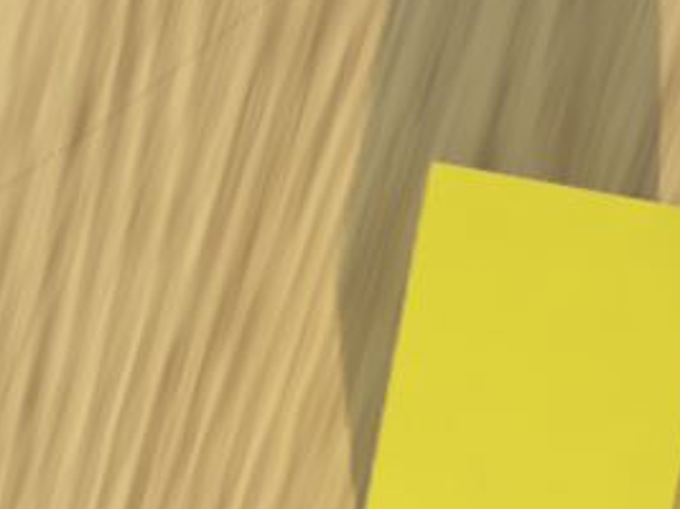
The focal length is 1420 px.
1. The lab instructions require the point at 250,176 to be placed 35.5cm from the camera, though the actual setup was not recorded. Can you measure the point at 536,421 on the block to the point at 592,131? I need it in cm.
7.7
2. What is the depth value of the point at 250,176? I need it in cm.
26.8
